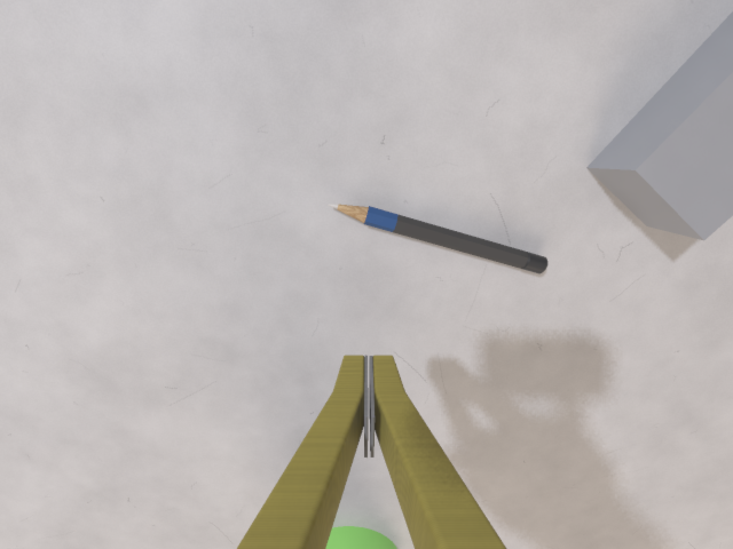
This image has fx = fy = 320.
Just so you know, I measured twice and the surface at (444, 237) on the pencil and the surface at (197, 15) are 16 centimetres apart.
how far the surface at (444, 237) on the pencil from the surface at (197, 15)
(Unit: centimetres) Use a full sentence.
The vector from the surface at (444, 237) on the pencil to the surface at (197, 15) has a length of 16 centimetres.
